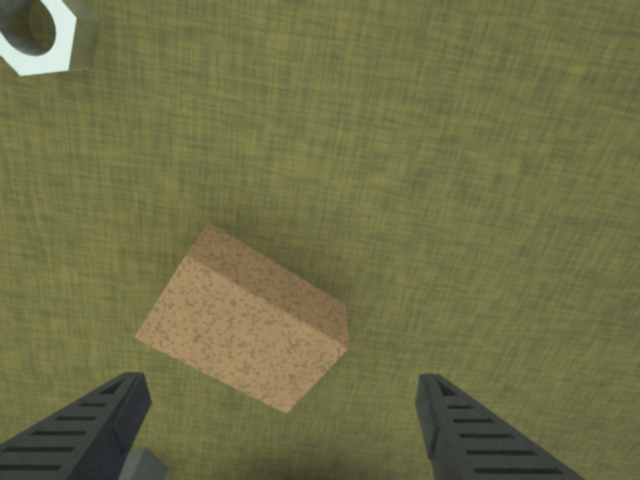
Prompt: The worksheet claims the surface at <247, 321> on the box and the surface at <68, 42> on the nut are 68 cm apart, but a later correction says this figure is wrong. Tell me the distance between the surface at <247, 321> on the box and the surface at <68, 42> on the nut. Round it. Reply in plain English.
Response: Straight-line distance, the surface at <247, 321> on the box to the surface at <68, 42> on the nut: 13 cm.

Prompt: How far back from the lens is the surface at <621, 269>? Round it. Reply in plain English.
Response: Seen from the camera, the surface at <621, 269> lies at a depth of 20 cm.

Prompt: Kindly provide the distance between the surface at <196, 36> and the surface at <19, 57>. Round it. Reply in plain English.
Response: The vector from the surface at <196, 36> to the surface at <19, 57> has a length of 6 cm.

